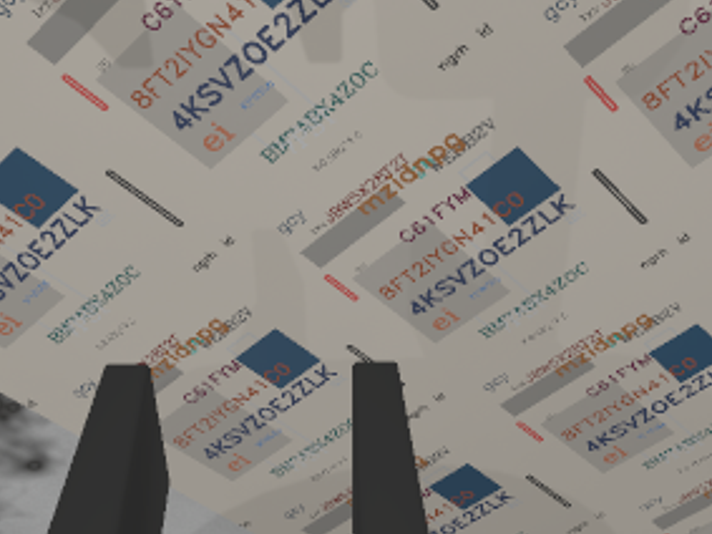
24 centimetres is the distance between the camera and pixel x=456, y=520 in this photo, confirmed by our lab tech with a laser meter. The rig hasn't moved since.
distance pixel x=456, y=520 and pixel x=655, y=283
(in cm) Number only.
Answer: 7.9
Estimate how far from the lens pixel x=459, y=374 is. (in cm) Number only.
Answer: 20.8
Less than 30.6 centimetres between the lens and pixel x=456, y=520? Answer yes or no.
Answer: Yes
